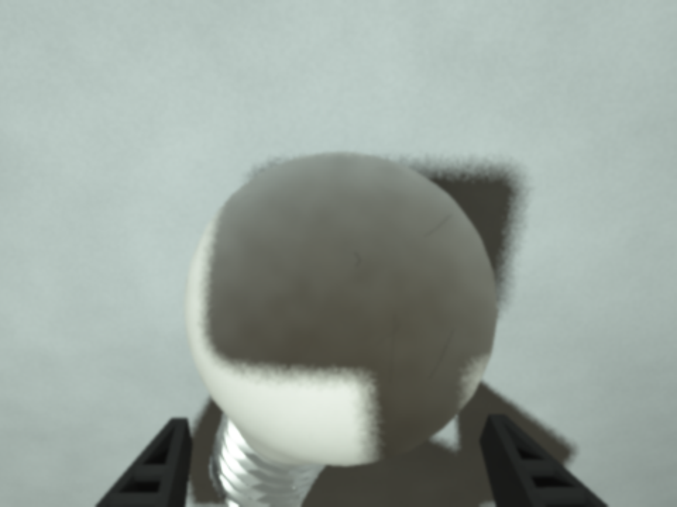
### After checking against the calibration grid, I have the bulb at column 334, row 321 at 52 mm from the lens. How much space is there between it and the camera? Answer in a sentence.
The camera sees the bulb at column 334, row 321 at a depth of 52 mm.

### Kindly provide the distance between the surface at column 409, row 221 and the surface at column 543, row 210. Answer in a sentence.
Measured in 3D, the distance from the surface at column 409, row 221 to the surface at column 543, row 210 is 43 mm.

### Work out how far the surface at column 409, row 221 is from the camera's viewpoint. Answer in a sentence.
The camera is separated from the surface at column 409, row 221 by 56 mm.

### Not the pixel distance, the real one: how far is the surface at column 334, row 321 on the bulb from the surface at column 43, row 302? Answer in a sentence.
Measured point to point, the surface at column 334, row 321 on the bulb and the surface at column 43, row 302 are 70 mm apart.

